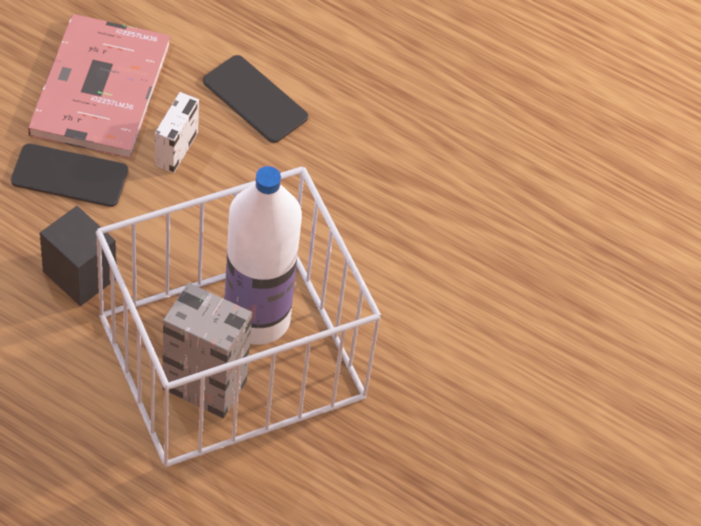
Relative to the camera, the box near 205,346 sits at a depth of 244 cm.
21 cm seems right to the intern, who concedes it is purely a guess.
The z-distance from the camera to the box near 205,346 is 244 cm.
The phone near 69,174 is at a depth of 274 cm.
